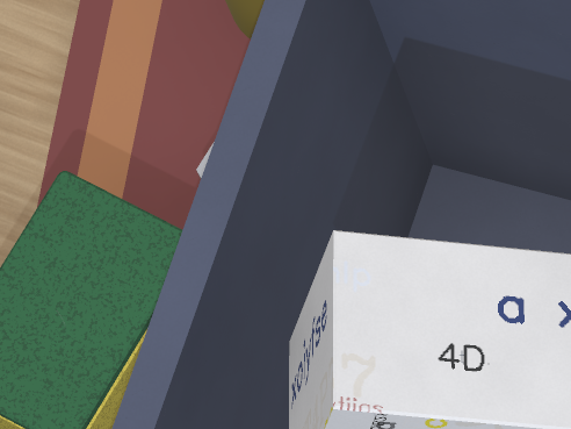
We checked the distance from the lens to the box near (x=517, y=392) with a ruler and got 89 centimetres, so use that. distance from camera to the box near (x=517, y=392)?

89 centimetres

